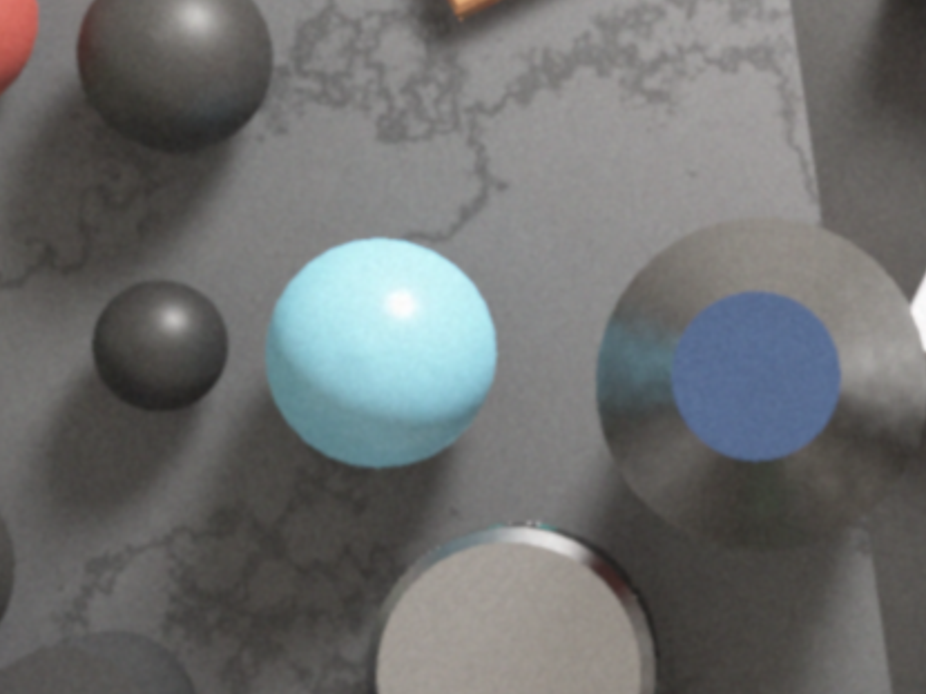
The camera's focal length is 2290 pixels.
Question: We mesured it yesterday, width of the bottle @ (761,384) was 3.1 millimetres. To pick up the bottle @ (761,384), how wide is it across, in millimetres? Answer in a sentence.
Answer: That 3.1 millimetres doesn't fit this picture. I'd estimate 73 millimetres.

